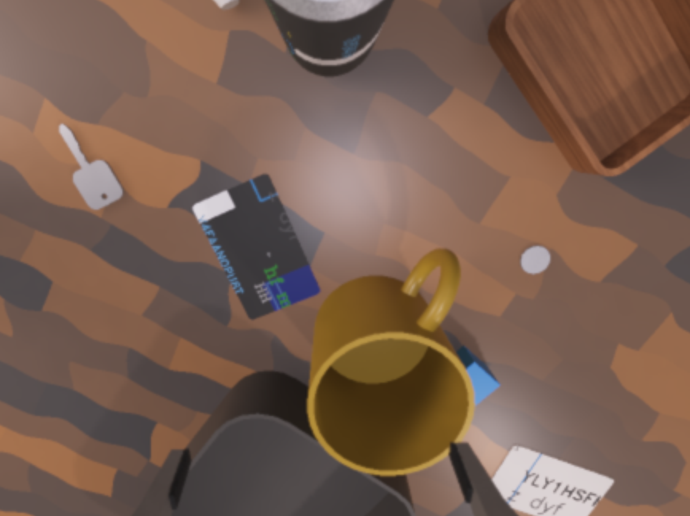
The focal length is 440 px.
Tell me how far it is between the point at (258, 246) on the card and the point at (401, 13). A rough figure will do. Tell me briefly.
Estimated: 16 cm.
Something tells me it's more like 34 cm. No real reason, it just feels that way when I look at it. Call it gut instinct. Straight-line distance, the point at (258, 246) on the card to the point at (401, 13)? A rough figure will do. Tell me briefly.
Around 16 cm, point to point.
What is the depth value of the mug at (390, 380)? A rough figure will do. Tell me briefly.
About 31 cm from the camera.
